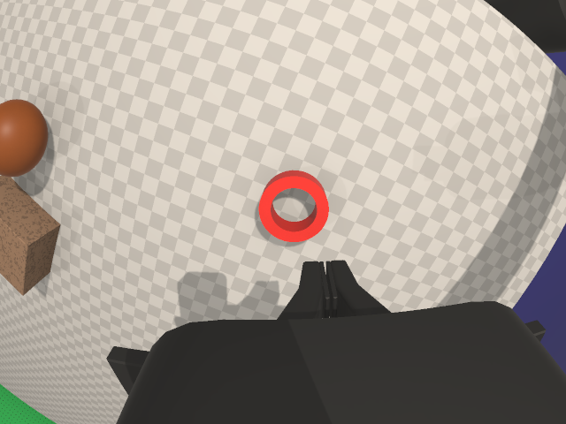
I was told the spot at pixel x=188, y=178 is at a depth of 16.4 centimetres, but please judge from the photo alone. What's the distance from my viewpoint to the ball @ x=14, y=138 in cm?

16 centimetres

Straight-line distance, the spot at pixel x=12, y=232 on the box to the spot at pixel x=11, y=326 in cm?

27.7 centimetres

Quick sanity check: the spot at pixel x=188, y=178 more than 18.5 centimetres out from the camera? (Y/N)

Y

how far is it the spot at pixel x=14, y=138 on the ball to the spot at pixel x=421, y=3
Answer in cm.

32.1 centimetres

